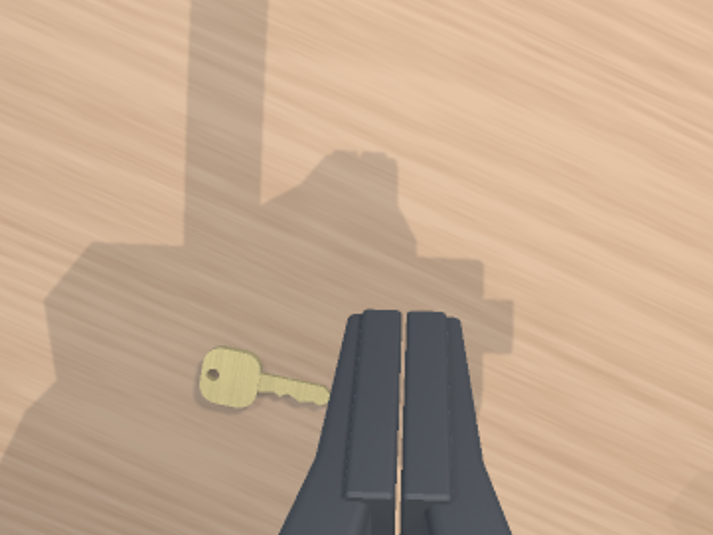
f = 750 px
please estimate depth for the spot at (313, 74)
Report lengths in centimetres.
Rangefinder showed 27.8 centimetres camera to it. It's 27.8 cm.
